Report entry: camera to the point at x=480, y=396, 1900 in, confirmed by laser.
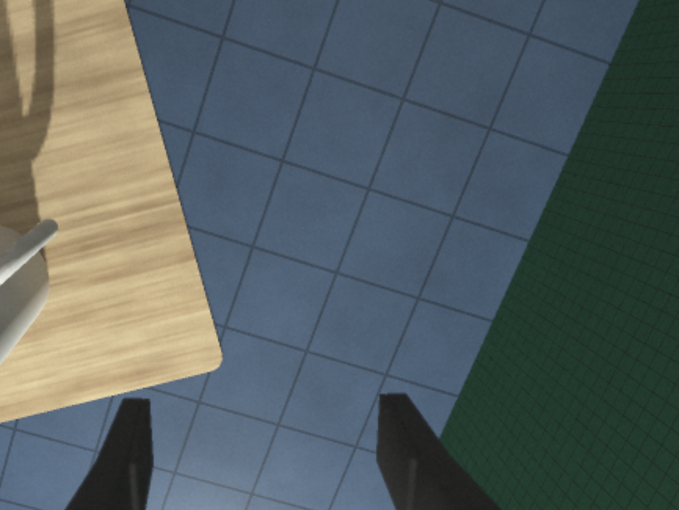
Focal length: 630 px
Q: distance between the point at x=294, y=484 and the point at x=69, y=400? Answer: 6.3 in
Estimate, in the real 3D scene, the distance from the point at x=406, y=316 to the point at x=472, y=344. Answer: 1.9 in
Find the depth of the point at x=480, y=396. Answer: I think there's been a mix-up: it looks like 32.1 in, not 1900 in.
